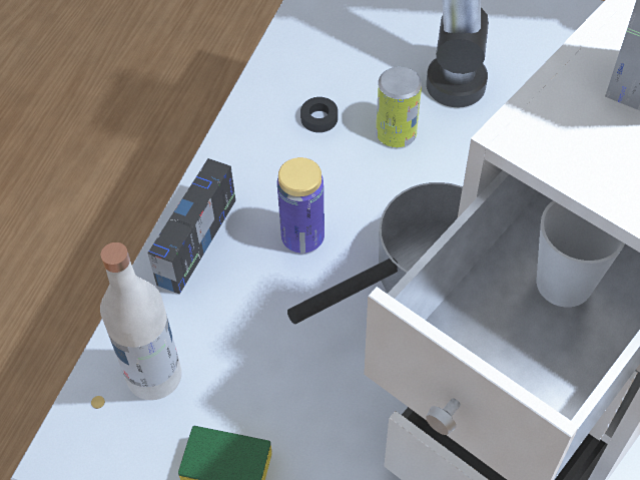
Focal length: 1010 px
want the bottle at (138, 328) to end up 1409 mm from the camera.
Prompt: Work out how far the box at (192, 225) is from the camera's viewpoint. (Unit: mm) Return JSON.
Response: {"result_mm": 1415}

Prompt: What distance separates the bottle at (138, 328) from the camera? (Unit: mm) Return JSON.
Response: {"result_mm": 1206}

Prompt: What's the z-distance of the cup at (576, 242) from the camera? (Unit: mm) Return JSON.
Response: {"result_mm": 1023}

